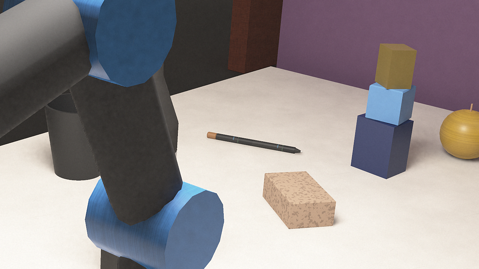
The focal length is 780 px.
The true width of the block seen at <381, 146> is 67 mm.
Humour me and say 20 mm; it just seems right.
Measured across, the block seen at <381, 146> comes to 67 mm.
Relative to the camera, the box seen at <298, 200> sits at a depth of 776 mm.
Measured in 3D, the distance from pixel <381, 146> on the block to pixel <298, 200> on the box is 188 mm.
